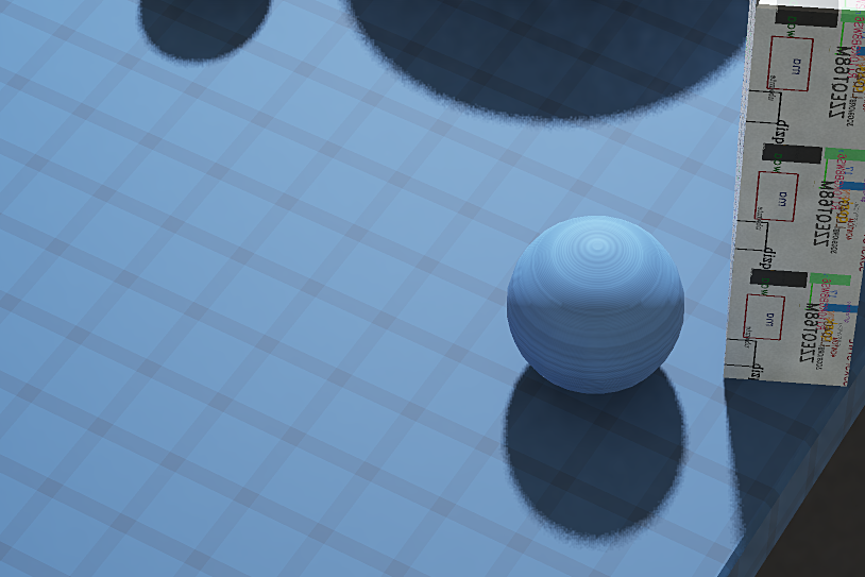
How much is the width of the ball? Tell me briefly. 5.2 cm wide.
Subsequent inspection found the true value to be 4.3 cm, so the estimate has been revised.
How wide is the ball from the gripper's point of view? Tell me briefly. No need to estimate: it's 4.3 cm.
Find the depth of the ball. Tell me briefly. 75.6 cm from the camera.
